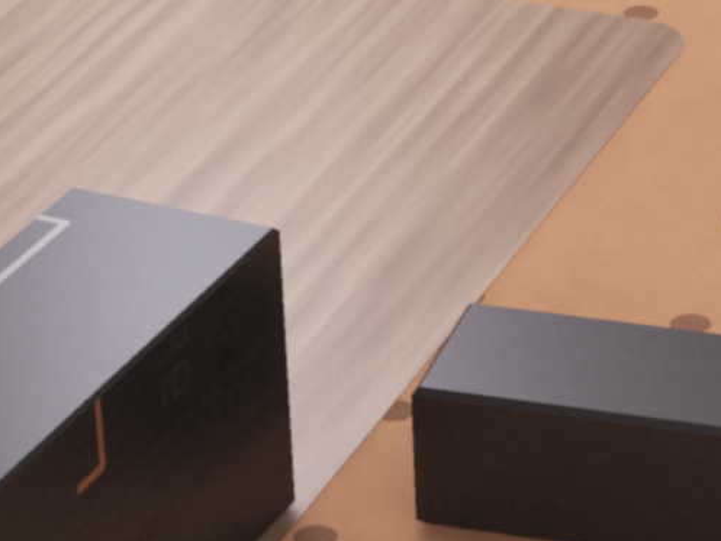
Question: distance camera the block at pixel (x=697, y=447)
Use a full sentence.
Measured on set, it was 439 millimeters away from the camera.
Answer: Measured from the camera, the block at pixel (x=697, y=447) is 439 millimeters away.

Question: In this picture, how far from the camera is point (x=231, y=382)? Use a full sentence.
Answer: The camera sees point (x=231, y=382) at a depth of 440 millimeters.

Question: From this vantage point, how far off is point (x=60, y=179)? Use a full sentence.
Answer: Measured from the camera, point (x=60, y=179) is 539 millimeters away.

